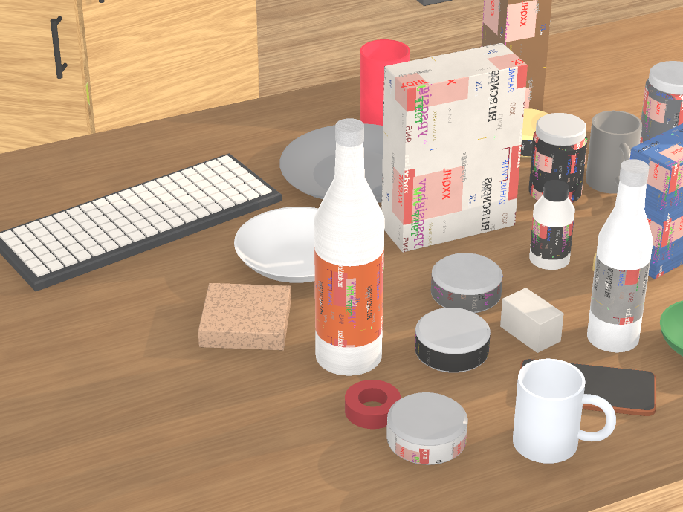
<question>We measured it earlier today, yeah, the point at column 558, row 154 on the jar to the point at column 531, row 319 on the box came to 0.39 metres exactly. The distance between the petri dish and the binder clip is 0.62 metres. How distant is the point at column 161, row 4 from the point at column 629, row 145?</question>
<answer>1.76 metres</answer>
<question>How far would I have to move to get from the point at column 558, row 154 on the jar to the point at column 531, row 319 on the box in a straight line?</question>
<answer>0.39 metres</answer>
